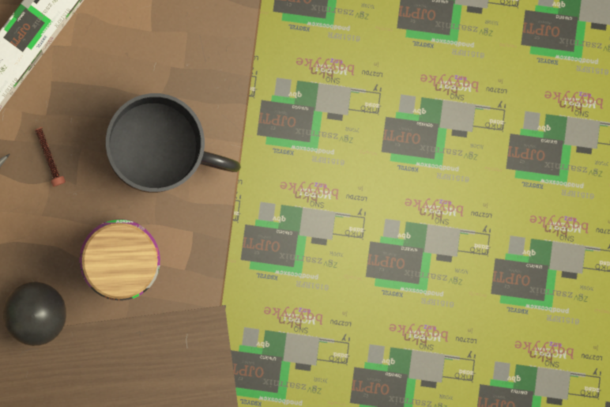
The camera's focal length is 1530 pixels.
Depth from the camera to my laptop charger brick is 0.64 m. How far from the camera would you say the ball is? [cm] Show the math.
Physical span ≈ 5.5 cm
Edges: (3, 314), (65, 314)
Span in the image = 65 - 3 = 62 px
Distance = focal length × physical span / span in the image = 1530 × 5.5 / 62 = 135.7 cm
